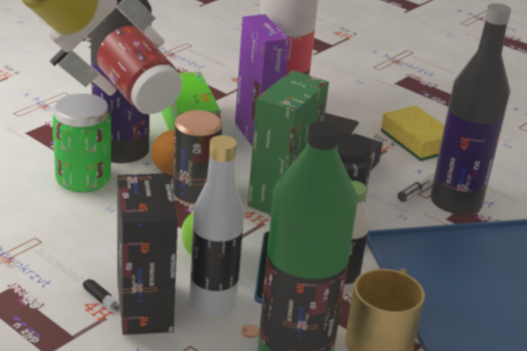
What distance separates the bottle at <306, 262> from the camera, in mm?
1041 mm from the camera.
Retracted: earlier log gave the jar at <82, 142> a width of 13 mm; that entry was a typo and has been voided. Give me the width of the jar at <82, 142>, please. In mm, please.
79 mm wide.
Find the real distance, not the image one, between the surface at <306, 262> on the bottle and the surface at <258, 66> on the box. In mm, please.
roughly 527 mm
